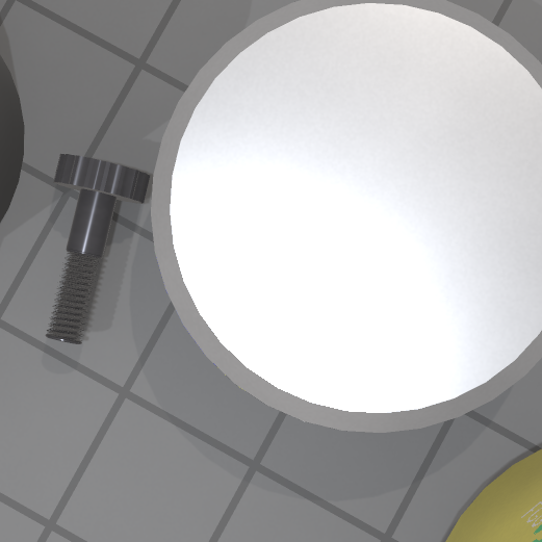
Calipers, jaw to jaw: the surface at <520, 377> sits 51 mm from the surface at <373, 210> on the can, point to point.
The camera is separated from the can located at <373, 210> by 277 mm.
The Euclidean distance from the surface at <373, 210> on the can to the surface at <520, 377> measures 51 mm.
